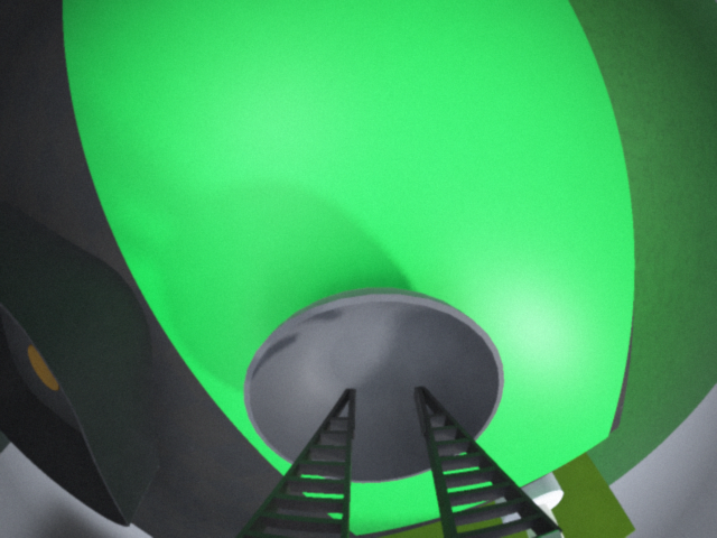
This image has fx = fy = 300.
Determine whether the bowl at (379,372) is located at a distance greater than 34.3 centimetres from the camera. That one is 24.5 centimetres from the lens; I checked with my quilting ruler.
nope
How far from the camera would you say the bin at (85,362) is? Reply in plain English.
The camera sees the bin at (85,362) at a depth of 14.7 centimetres.
